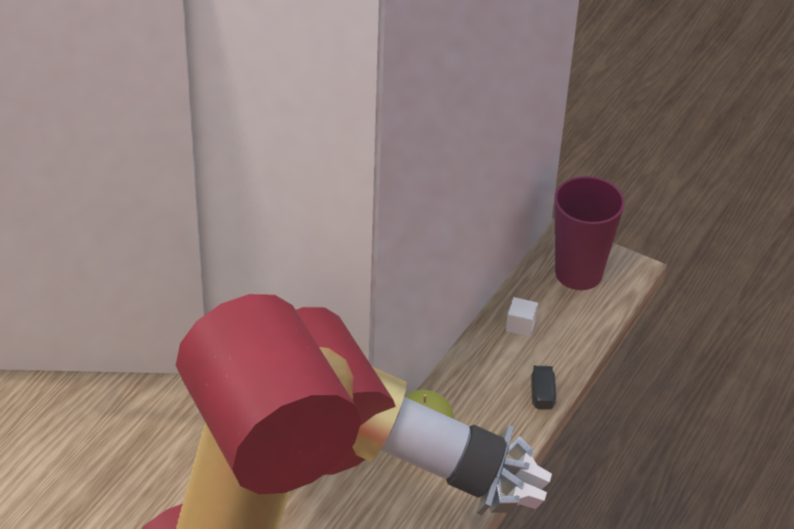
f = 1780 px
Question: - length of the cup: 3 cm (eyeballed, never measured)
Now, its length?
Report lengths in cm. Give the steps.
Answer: Distance from the camera ≈ 197.7 cm
Endpoints: (589, 176), (589, 288)
Span in the image = 288 - 176 = 112 px
Actual span = distance from the camera · span in the image / focal length = 197.7 · 112 / 1780 = 12.4 cm
